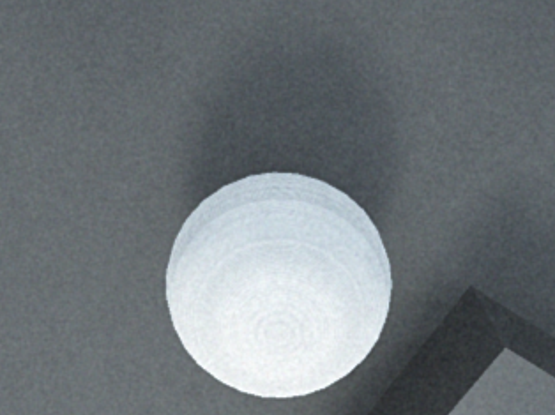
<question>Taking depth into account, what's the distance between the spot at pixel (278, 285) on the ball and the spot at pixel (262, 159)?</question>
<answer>Approx. 44 mm.</answer>
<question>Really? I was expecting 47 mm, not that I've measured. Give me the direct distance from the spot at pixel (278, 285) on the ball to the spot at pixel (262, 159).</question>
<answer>Approx. 44 mm.</answer>
